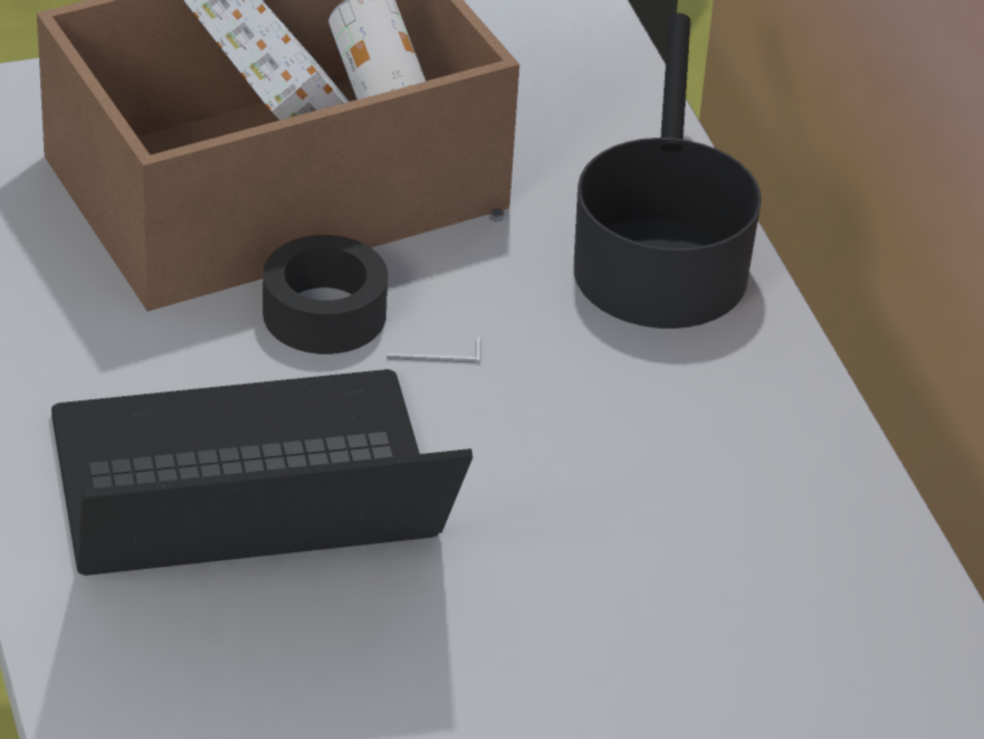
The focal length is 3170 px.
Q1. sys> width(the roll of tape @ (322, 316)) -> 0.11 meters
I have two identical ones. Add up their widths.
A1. 0.22 meters

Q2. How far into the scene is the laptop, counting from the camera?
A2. 2.49 meters

